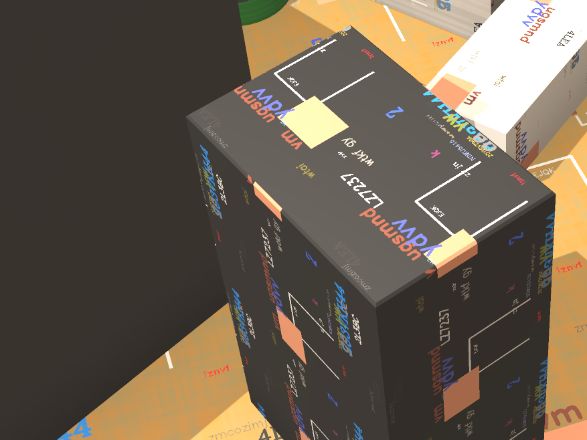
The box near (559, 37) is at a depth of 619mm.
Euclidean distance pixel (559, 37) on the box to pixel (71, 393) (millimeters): 262
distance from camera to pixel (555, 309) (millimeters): 569
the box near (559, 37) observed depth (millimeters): 619
